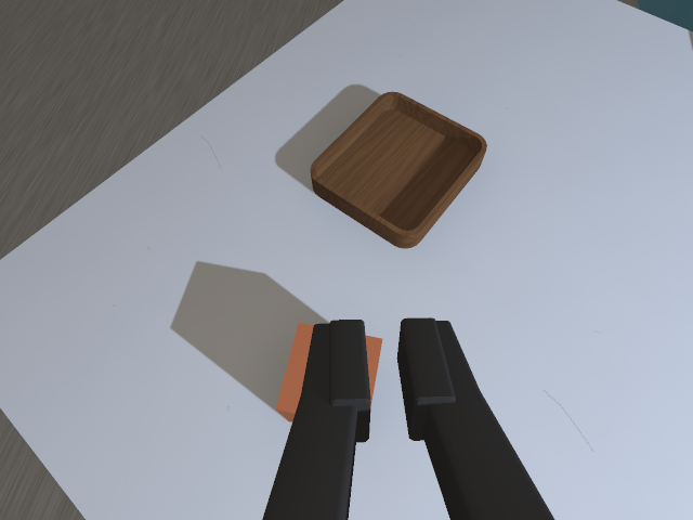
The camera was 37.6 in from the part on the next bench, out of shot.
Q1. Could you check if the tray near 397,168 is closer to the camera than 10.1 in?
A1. no

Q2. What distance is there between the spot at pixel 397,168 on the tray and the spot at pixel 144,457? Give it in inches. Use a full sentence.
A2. The spot at pixel 397,168 on the tray and the spot at pixel 144,457 are 9.1 in apart.

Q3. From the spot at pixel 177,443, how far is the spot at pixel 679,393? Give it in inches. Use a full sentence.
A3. The segment joining the spot at pixel 177,443 and the spot at pixel 679,393 has a length of 10.6 in.

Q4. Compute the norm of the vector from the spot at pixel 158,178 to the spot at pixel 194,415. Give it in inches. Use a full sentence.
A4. The segment joining the spot at pixel 158,178 and the spot at pixel 194,415 has a length of 6.5 in.

